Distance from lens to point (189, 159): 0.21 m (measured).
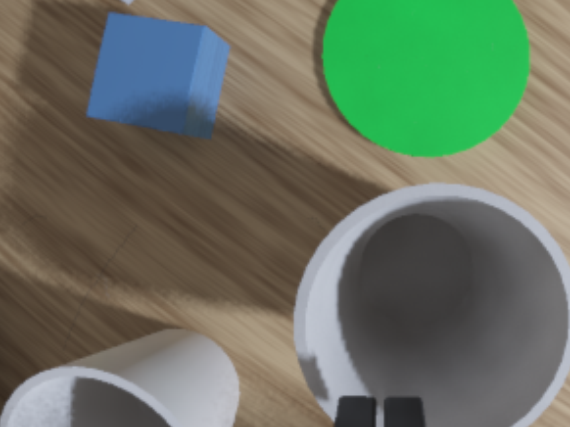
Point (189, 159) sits 0.21 m from the camera.
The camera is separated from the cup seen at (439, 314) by 0.198 m.
